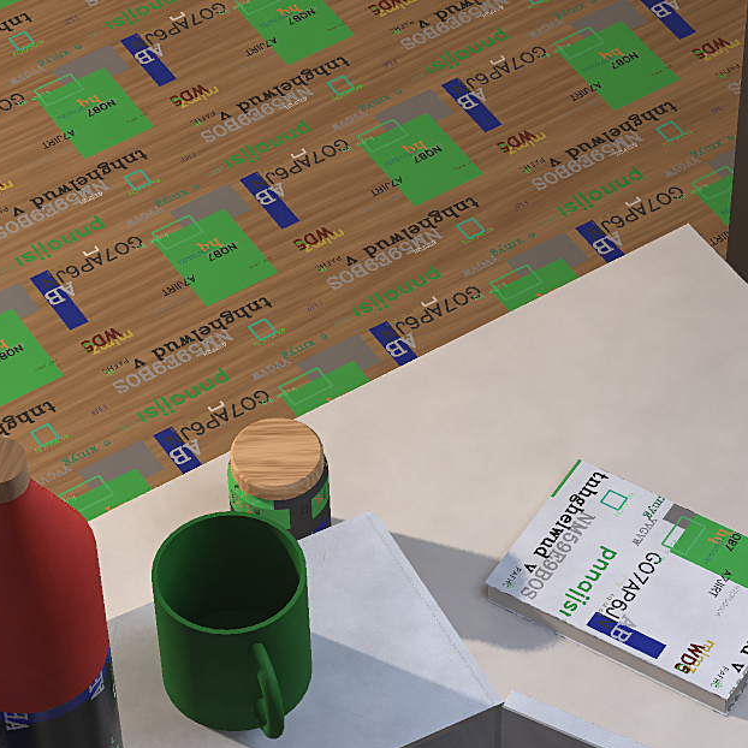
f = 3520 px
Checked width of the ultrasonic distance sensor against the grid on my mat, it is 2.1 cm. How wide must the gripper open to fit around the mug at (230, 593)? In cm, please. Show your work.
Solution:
Depth ≈ 198.1 cm
Endpoints: (158, 630), (308, 621)
Span in pixels = √((308 - 158)² + (630 - 621)²) = 150 px
Actual span = depth · span in pixels / focal length = 198.1 · 150 / 3520 = 8.4 cm
